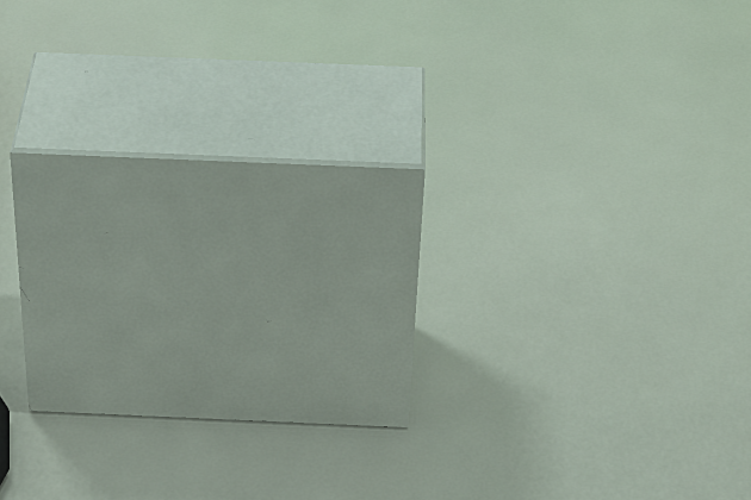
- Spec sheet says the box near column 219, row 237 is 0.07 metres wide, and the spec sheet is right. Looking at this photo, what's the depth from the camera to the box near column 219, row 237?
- 0.398 metres
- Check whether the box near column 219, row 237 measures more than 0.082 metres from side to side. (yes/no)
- no
